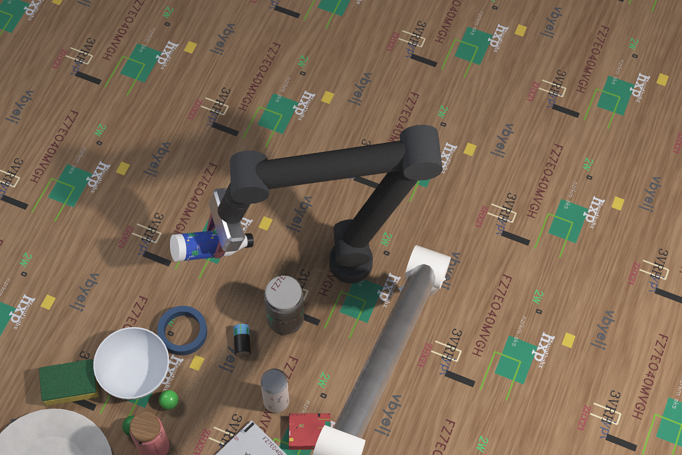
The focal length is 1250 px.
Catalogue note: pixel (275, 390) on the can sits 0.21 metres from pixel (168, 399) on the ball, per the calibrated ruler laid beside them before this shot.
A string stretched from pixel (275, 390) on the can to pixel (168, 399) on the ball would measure 0.21 metres.
